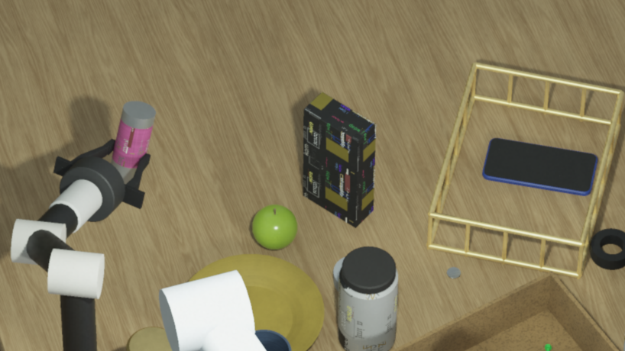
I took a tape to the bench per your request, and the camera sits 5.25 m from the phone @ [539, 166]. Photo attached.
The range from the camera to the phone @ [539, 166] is 5.25 m.
